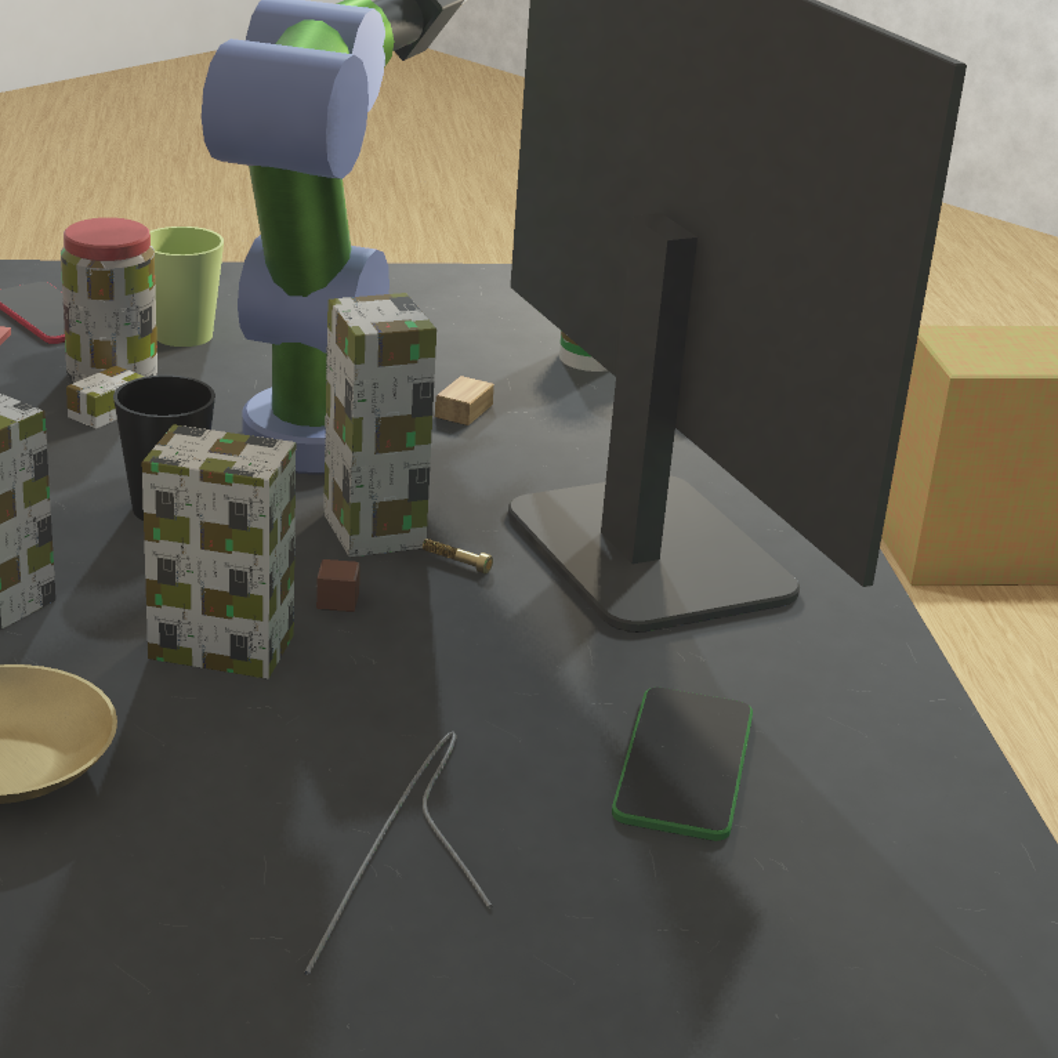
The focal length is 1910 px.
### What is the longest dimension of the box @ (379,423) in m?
0.21 m

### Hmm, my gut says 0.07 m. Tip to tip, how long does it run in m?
0.21 m

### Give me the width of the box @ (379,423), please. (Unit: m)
0.09 m

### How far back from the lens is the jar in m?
1.74 m

